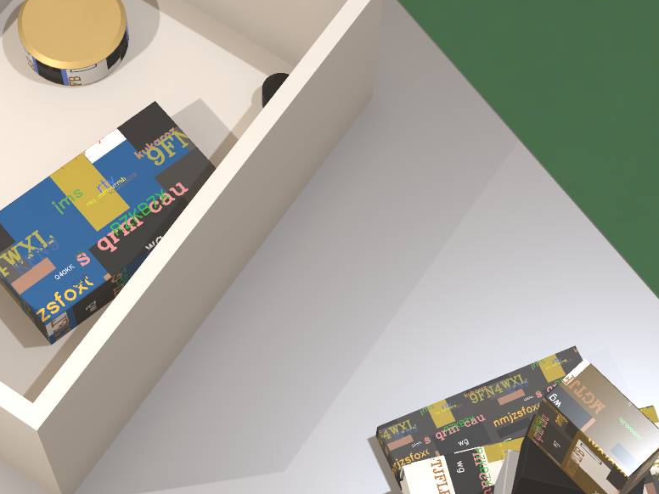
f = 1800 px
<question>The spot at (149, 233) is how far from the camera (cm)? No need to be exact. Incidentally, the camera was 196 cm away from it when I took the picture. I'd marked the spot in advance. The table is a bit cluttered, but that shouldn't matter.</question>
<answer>196</answer>
